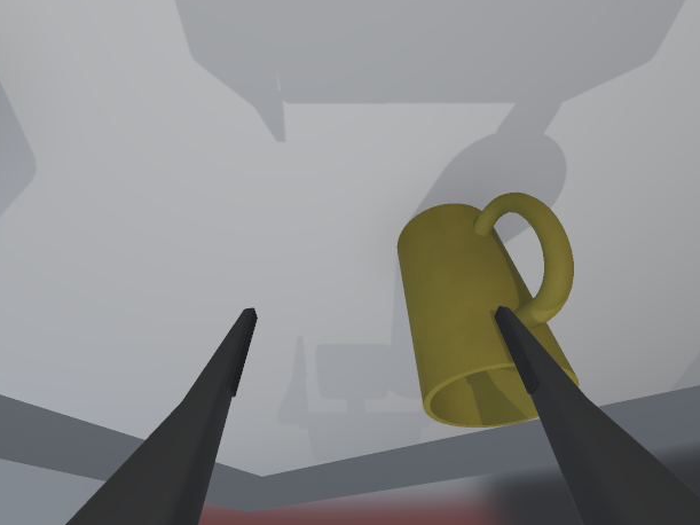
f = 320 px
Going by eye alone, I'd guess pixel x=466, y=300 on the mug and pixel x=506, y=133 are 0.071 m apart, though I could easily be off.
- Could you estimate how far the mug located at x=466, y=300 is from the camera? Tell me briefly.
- About 0.145 m.
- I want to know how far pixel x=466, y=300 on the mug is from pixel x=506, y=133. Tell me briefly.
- Roughly 0.097 m.
